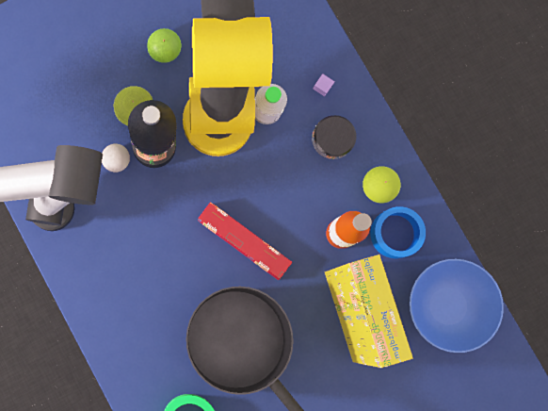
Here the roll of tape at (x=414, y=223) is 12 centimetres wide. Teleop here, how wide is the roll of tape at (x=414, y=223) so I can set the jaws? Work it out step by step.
Real size ≈ 12.0 cm (your figure)
Answer: 12.0 cm
